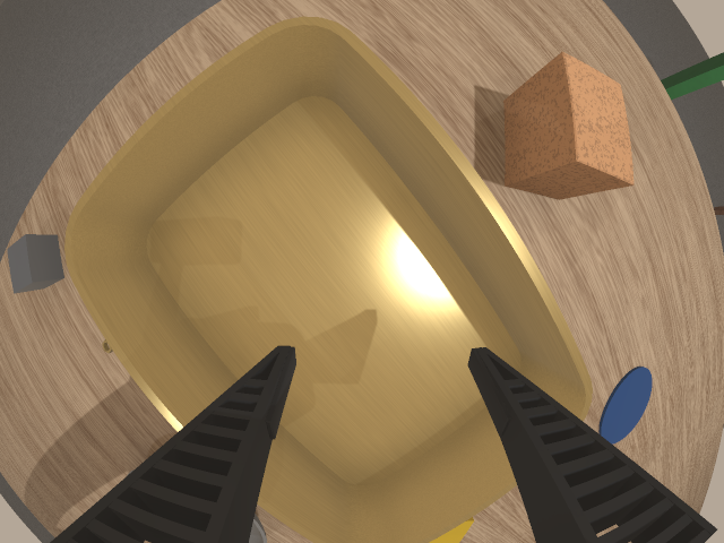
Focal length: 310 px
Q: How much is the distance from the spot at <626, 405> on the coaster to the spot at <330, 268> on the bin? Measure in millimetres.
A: 334 mm
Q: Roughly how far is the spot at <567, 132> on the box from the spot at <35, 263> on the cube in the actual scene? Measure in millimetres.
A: 365 mm
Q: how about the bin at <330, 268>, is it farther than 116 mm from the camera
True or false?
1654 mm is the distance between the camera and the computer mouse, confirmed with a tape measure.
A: true
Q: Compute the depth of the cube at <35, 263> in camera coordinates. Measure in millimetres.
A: 139 mm
